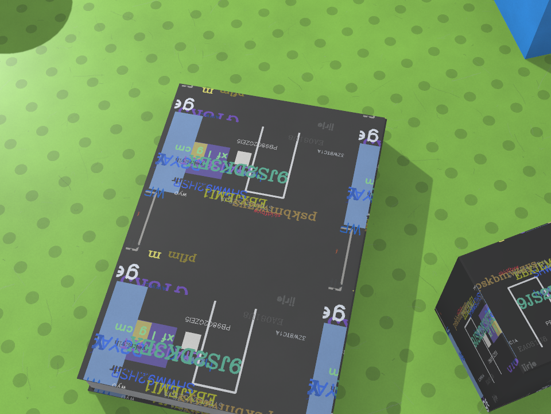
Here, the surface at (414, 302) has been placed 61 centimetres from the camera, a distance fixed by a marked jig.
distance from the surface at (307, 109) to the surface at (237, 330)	20.7 centimetres.
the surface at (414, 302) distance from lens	61 centimetres.
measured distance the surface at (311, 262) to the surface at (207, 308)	8.8 centimetres.
